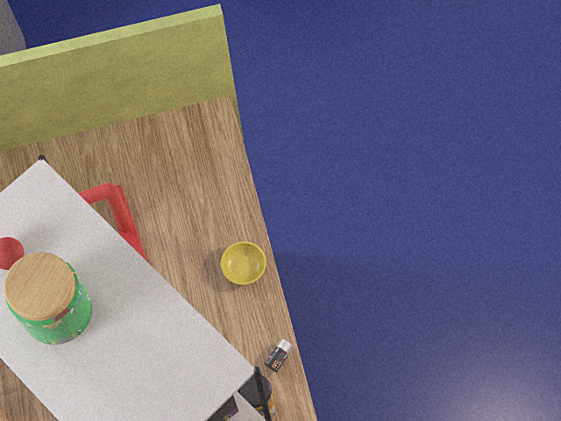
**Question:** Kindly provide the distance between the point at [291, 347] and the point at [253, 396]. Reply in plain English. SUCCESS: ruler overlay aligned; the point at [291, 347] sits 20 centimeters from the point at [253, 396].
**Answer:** Straight-line distance, the point at [291, 347] to the point at [253, 396]: 20 centimeters.

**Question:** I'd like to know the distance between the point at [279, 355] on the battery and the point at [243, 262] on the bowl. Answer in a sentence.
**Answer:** A string stretched from the point at [279, 355] on the battery to the point at [243, 262] on the bowl would measure 22 centimeters.

